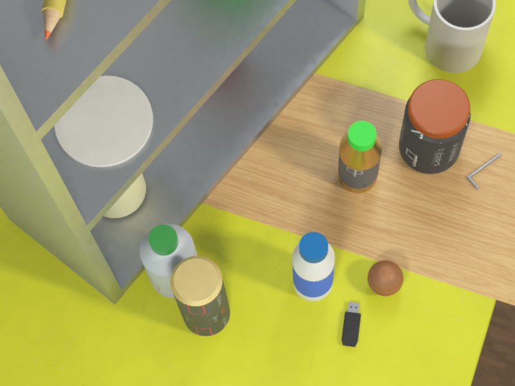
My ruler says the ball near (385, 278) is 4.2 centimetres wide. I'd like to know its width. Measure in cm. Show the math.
Physical size = 4.2 cm (as stated)
So the width is 4.2 cm.
